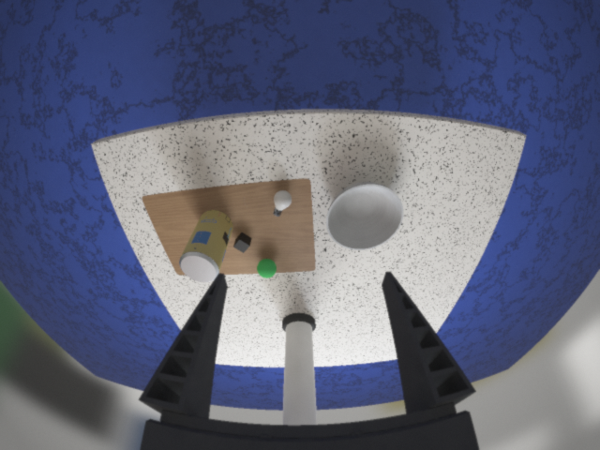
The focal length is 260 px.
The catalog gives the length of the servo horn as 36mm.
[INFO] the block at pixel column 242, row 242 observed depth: 466mm
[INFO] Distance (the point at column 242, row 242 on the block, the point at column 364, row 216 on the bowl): 228mm
